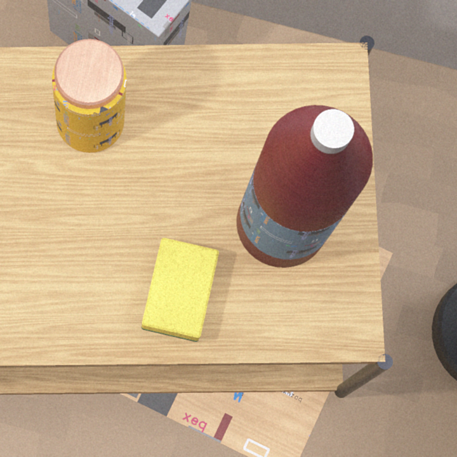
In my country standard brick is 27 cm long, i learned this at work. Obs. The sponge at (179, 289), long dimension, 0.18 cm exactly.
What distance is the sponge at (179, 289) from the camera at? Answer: roughly 132.1 cm
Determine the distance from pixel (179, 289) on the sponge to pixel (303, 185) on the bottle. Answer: roughly 24.3 cm
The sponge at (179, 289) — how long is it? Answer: That 0.18 cm doesn't fit this picture. I'd estimate 8.8 cm.
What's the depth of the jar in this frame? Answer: roughly 123.9 cm
